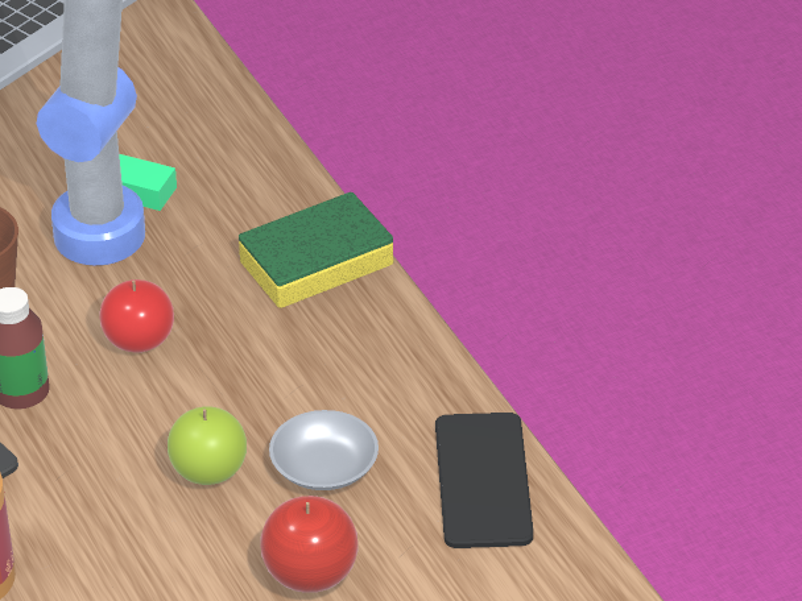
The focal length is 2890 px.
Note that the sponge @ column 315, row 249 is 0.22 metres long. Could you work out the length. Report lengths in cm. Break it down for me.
True size = 22.0 cm (your figure)
Answer: 22.0 cm
